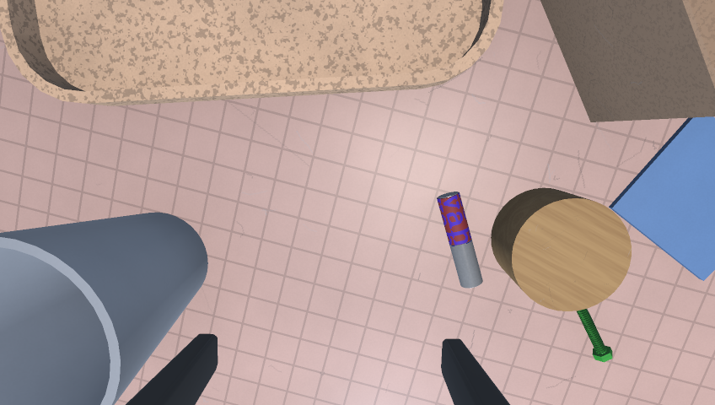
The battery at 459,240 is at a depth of 8 inches.
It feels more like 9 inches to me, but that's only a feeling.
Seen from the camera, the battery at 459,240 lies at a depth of 8 inches.
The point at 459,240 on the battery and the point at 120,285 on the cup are 5 inches apart.
